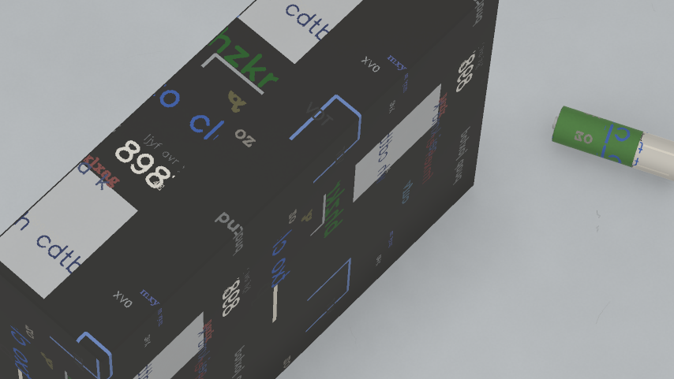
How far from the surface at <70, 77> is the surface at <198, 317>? about 8 inches
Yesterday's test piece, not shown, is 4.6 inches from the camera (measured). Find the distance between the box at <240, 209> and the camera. about 47 inches
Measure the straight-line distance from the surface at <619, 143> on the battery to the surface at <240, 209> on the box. about 9 inches
